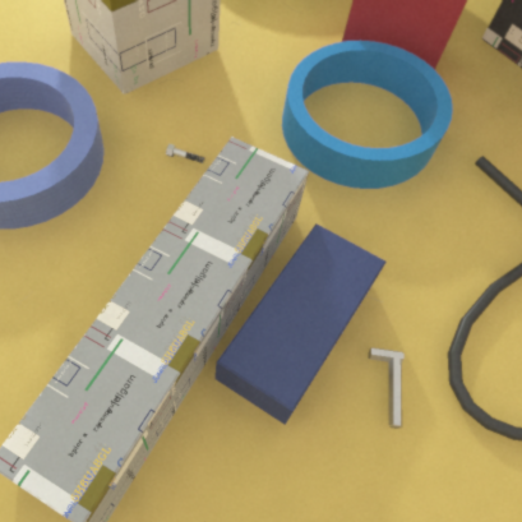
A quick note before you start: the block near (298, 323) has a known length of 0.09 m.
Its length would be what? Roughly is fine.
0.09 m.
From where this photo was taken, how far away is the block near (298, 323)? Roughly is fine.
About 0.24 m.
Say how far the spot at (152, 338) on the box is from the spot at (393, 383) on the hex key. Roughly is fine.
About 0.11 m.
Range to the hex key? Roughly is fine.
About 0.25 m.
